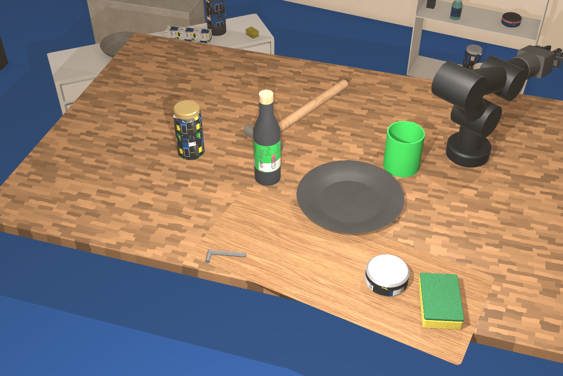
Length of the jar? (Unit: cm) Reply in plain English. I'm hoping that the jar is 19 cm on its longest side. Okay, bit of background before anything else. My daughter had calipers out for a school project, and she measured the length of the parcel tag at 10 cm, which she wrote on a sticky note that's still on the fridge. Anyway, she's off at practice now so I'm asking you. I make the jar about 14 cm.
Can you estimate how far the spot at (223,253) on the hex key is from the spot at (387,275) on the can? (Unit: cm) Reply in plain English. Just about 33 cm.
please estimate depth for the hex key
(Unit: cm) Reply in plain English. Roughly 147 cm.
